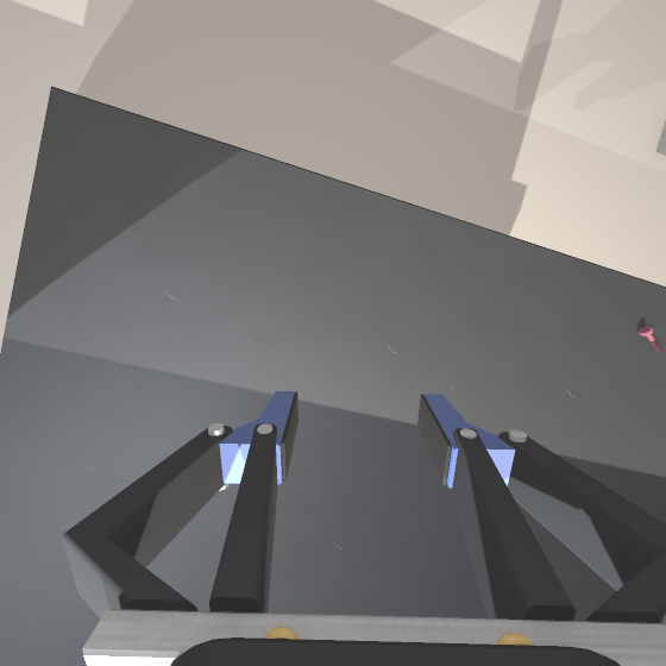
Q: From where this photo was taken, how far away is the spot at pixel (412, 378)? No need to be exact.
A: Around 0.33m
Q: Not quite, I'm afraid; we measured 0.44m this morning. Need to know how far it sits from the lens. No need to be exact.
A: 0.44m
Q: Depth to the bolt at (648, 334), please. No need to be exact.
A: Around 0.47m
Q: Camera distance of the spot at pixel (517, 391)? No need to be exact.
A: Around 0.46m
